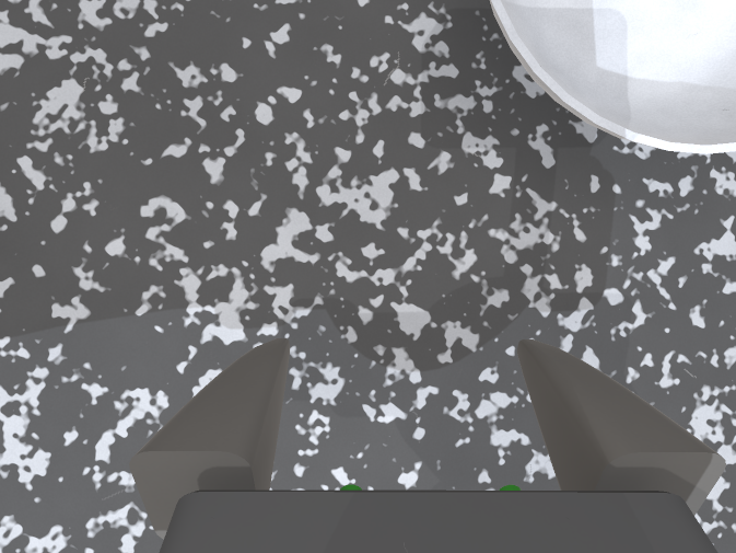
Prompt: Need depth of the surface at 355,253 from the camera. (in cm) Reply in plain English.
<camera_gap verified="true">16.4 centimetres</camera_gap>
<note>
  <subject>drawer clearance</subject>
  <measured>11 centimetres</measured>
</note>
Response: Using the given value, 16.4 centimetres.

